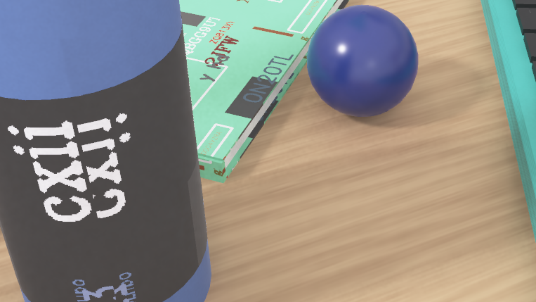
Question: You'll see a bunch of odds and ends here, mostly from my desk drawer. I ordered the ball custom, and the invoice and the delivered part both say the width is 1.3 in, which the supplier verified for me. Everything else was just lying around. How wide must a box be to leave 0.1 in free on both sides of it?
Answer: 1.5 in

